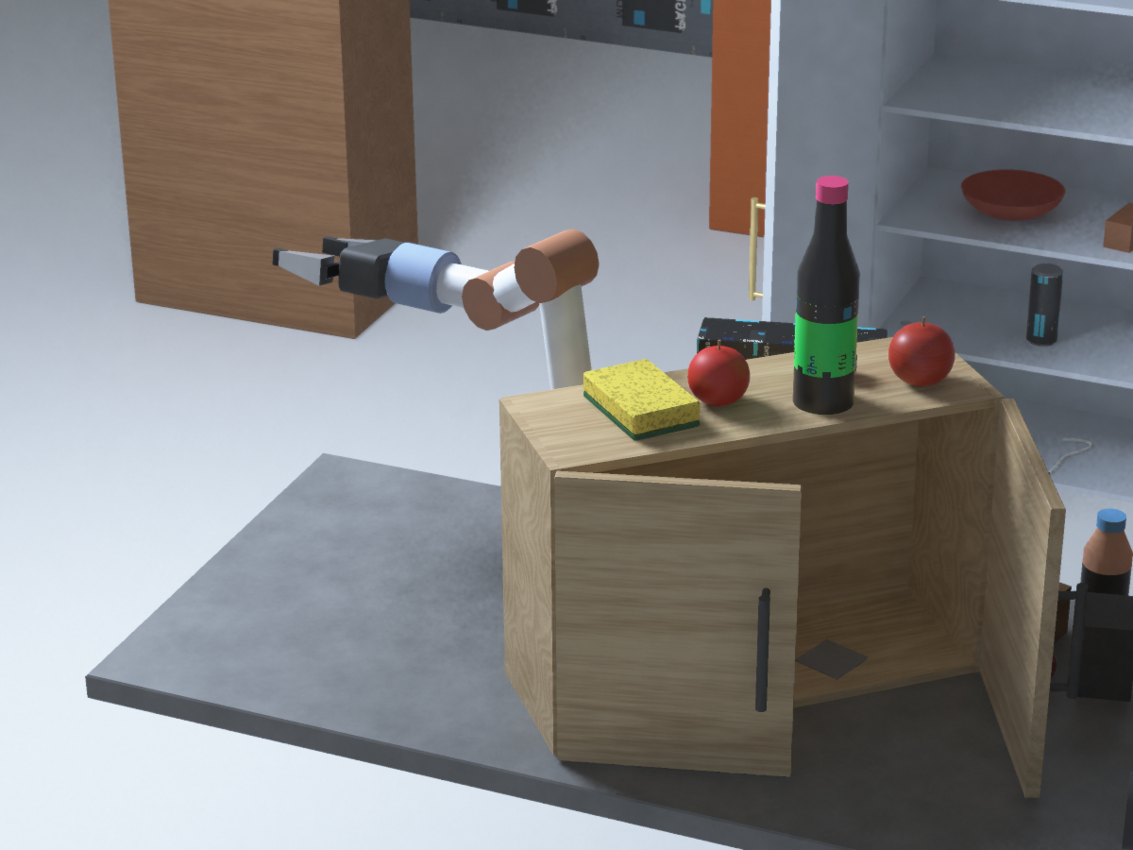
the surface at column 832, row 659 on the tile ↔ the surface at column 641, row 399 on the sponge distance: 39 centimeters.
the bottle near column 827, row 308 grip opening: 6 centimeters.
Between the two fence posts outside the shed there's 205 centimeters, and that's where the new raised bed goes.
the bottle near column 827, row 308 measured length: 24 centimeters.
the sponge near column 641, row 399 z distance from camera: 245 centimeters.
